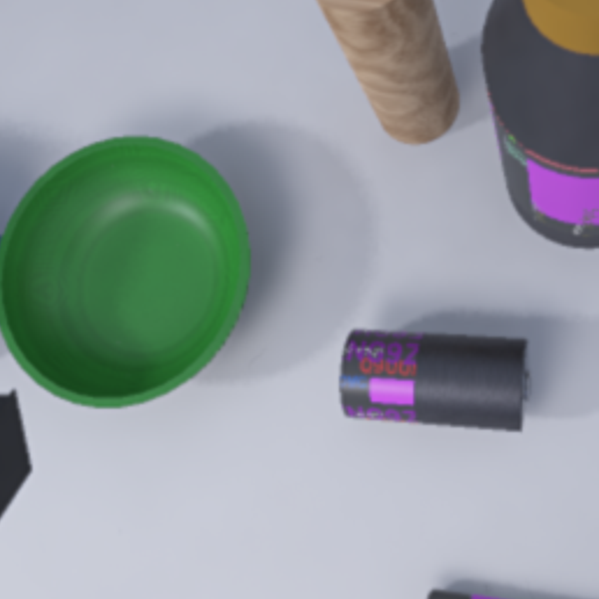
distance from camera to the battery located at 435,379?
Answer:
223 mm.
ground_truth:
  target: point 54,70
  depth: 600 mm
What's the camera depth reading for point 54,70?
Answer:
600 mm.
